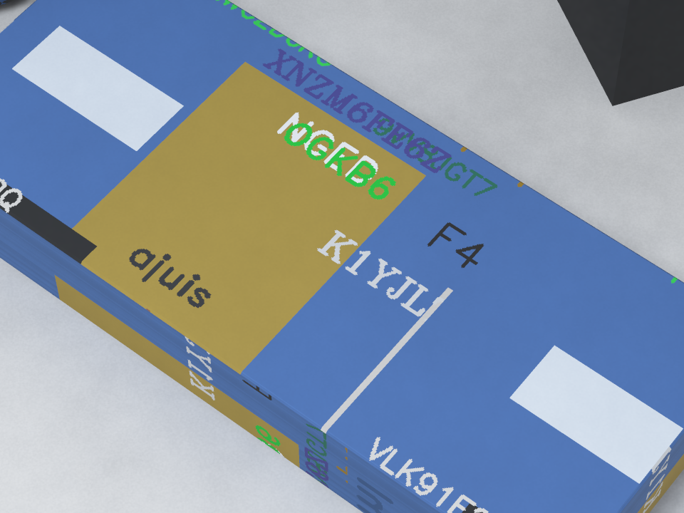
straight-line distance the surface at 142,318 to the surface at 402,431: 8.8 centimeters.
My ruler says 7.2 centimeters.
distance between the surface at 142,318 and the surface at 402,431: 7.2 centimeters.
